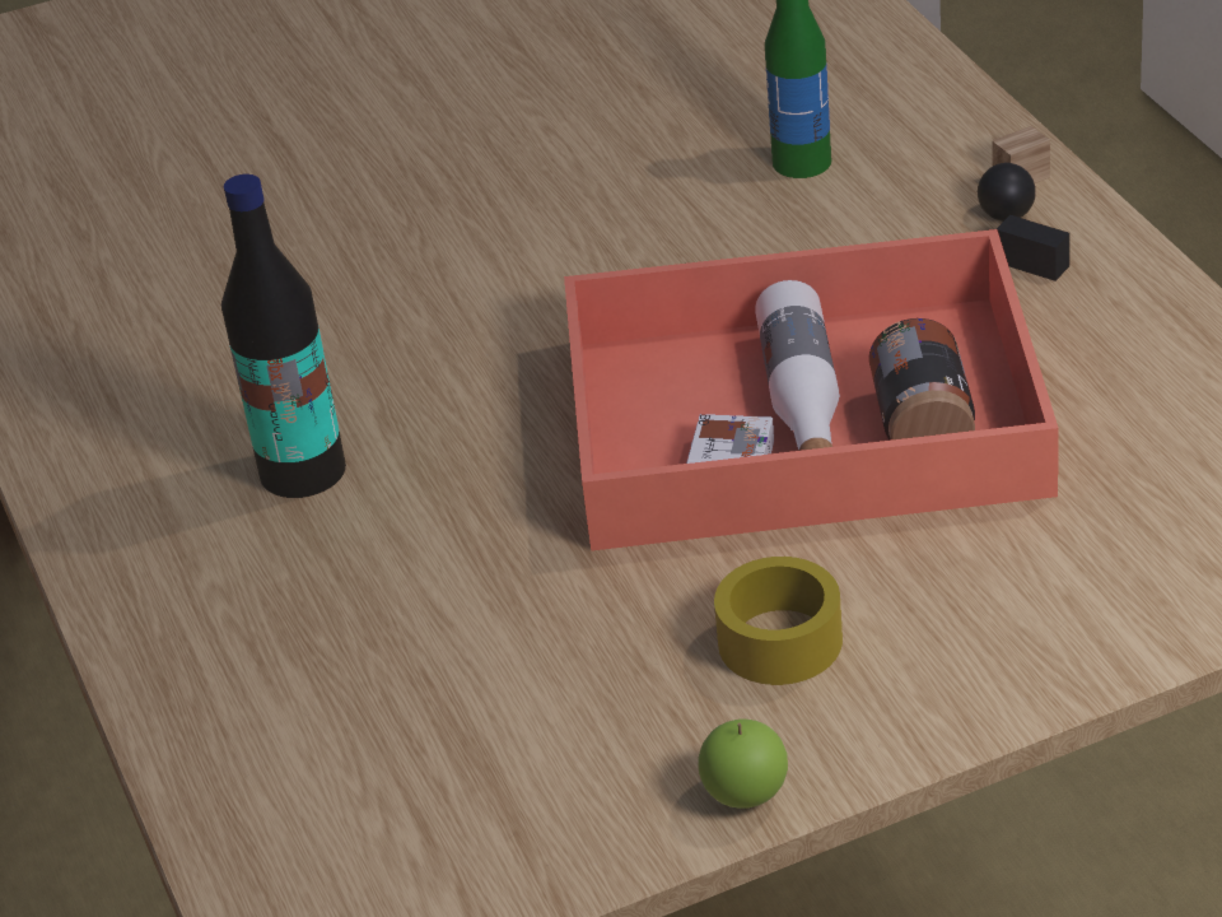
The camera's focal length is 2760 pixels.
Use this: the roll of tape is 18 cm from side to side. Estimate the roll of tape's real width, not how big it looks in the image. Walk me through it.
Physical span ~ 18.0 cm (your figure)
So the width is 18.0 cm.
